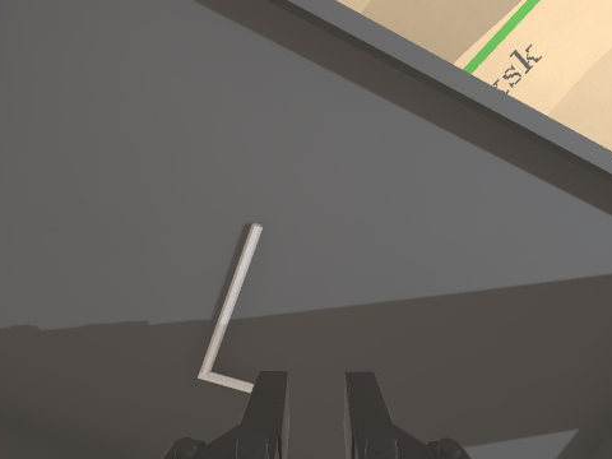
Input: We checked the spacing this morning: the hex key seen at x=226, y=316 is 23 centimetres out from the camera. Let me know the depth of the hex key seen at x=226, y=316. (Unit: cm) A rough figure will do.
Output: 23
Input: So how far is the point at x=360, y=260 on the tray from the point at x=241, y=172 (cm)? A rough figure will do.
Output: 8
